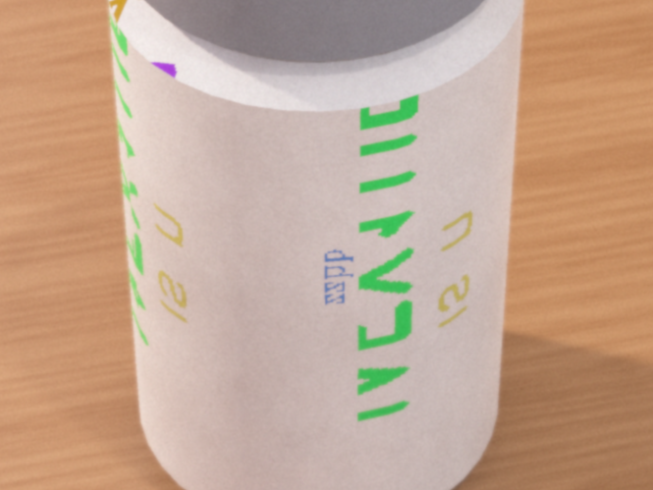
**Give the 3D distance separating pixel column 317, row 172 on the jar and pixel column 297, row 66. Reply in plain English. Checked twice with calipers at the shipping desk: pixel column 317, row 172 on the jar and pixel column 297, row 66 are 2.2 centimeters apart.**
Measured in 3D, the distance from pixel column 317, row 172 on the jar to pixel column 297, row 66 is 2.2 centimeters.

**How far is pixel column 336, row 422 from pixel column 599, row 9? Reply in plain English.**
Pixel column 336, row 422 and pixel column 599, row 9 are 21 centimeters apart.

